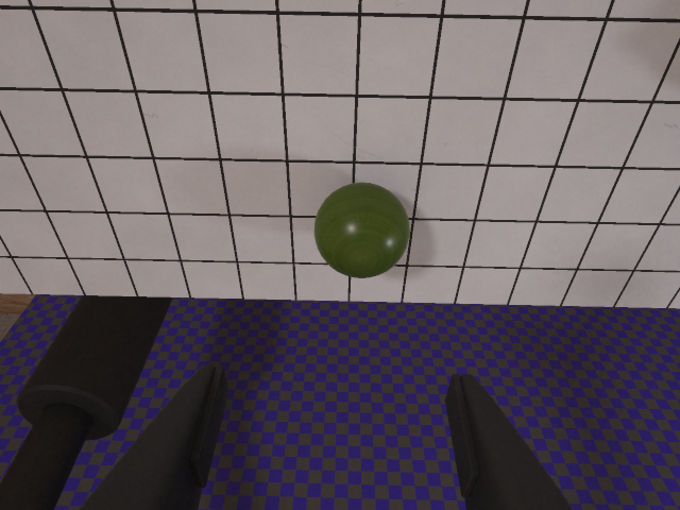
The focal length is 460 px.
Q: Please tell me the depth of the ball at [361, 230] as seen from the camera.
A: About 24.6 centimetres.
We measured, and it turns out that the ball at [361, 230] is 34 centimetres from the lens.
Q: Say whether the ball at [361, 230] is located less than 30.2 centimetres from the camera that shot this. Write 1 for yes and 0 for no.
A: 0
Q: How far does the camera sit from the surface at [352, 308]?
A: About 111.1 centimetres.
